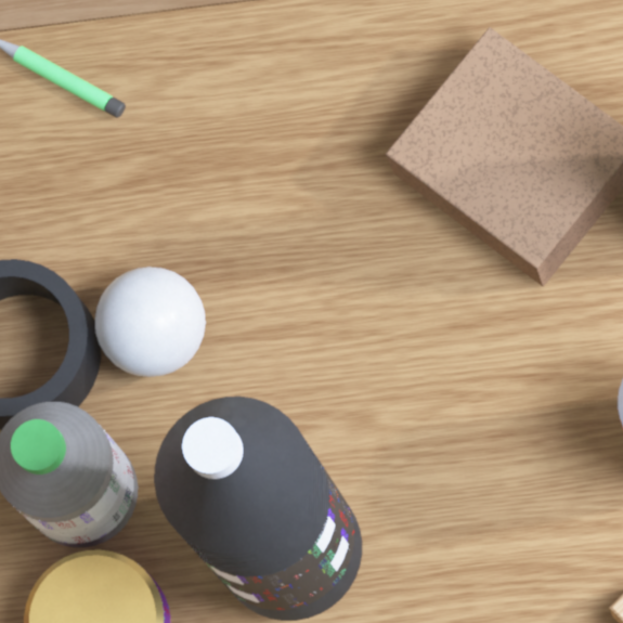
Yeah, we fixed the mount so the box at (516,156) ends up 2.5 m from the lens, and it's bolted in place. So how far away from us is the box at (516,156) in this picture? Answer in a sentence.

The stated value is 2.5 m.

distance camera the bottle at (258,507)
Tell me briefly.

2.26 m.

